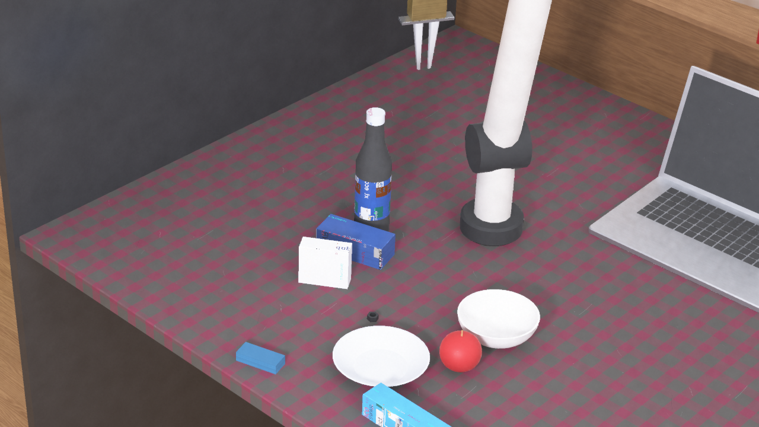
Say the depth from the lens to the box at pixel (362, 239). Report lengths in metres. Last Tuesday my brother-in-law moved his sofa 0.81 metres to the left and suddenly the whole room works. 2.66
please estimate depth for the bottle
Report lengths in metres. 2.66
